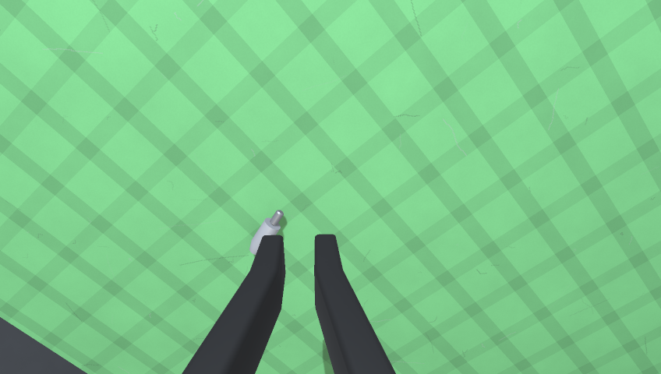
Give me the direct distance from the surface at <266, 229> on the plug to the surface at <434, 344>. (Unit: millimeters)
about 173 millimeters
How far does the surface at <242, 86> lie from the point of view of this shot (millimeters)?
about 239 millimeters
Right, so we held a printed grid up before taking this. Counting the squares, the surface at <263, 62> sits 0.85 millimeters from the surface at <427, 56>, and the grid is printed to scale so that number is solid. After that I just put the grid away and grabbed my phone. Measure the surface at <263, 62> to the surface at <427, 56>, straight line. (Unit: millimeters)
Roughly 97 millimeters. The 0.85 millimeters figure must have the wrong number or unit.
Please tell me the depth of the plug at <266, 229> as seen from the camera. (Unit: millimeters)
about 266 millimeters
